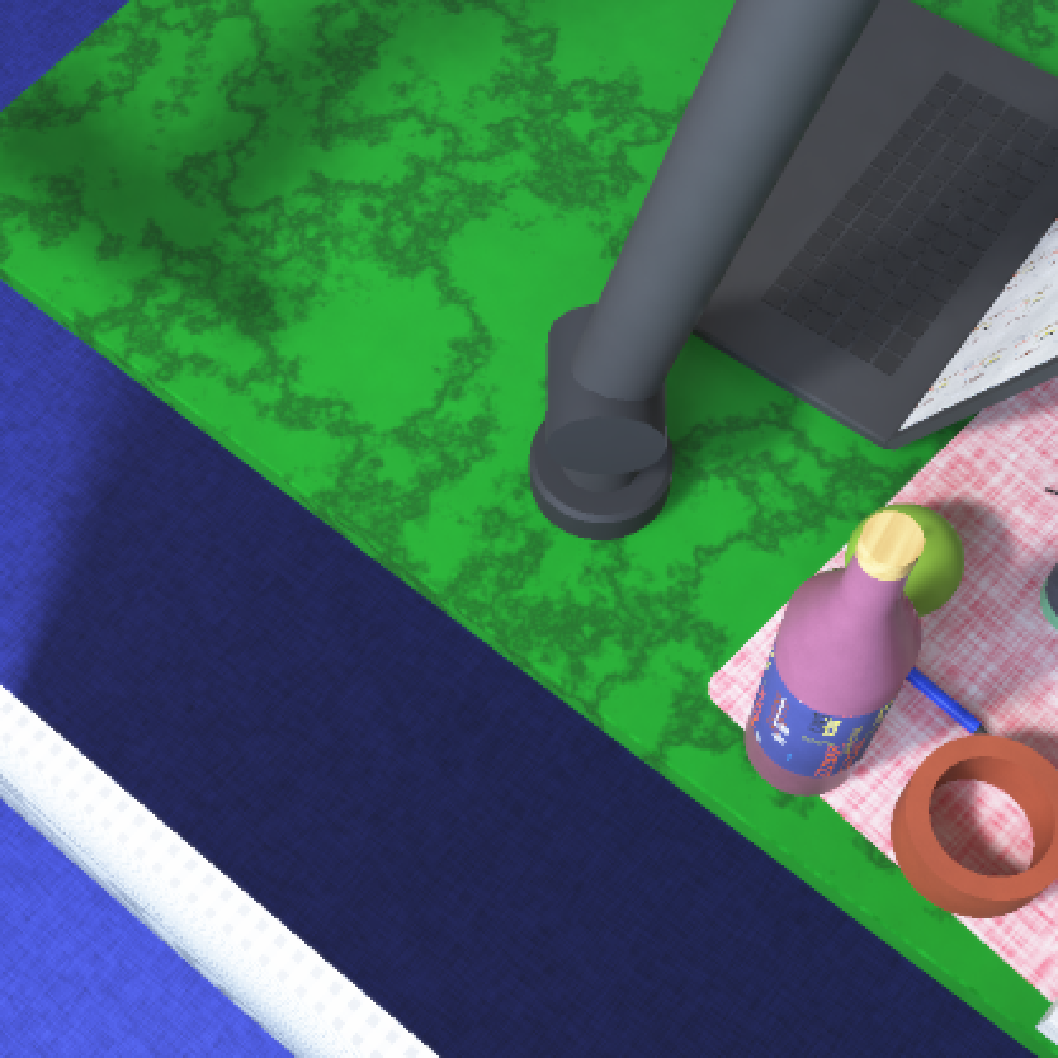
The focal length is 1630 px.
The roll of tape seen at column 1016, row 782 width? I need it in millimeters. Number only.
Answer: 113
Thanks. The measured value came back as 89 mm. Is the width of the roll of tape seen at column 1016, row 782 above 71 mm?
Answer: Yes.
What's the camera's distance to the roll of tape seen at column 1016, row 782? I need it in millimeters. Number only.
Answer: 809
